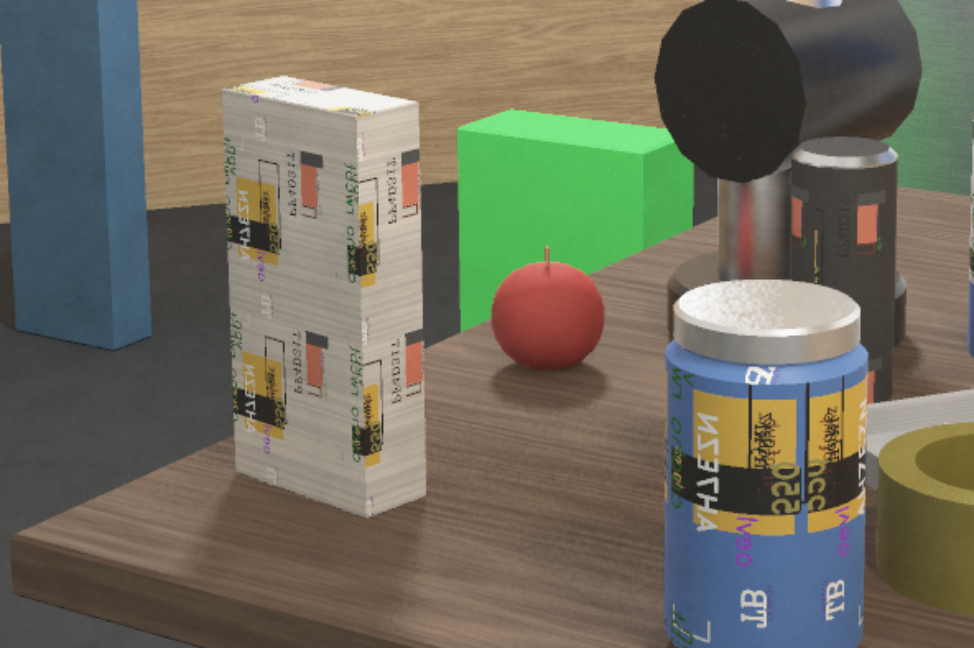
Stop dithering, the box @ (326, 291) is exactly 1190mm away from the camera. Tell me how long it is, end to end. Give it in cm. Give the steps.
Distance from the camera ≈ 119.0 cm (given)
Edges: (320, 83), (328, 504)
Apparent span = √((328 − 320)² + (504 − 83)²) = 421 px
Focal length ≈ 2590 px
True span = distance from the camera × apparent span / focal length = 119.0 × 421 / 2590 = 19.3 cm
